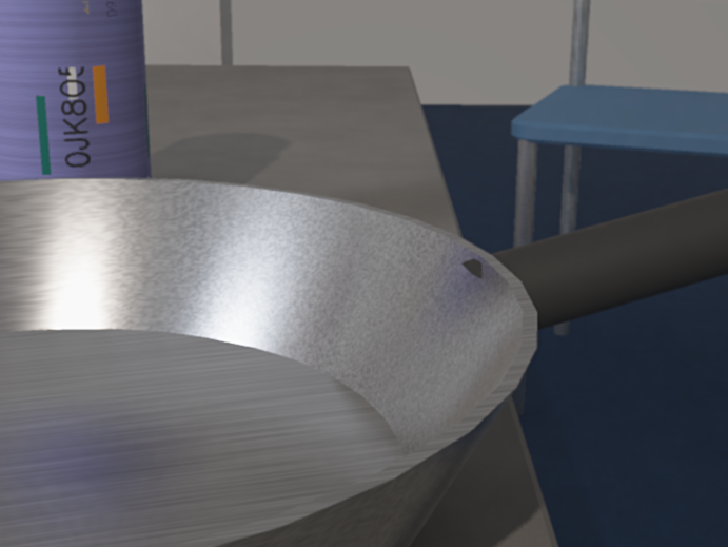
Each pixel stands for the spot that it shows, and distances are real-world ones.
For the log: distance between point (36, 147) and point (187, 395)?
145 mm

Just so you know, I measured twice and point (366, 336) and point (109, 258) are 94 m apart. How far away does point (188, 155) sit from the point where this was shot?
625 mm

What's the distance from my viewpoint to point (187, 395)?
302 mm

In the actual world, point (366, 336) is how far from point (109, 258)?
I think there's been a mix-up: it looks like 94 mm, not 94 m.

